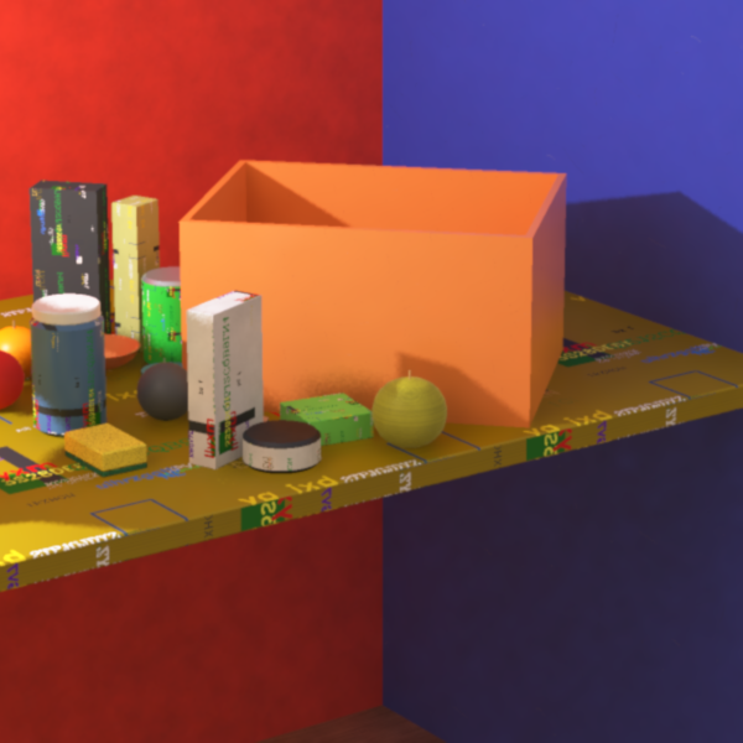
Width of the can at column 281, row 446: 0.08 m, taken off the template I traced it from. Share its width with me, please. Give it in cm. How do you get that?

Physical size ≈ 8.0 cm (as stated)
No estimate is needed, so the answer is 8.0 cm.
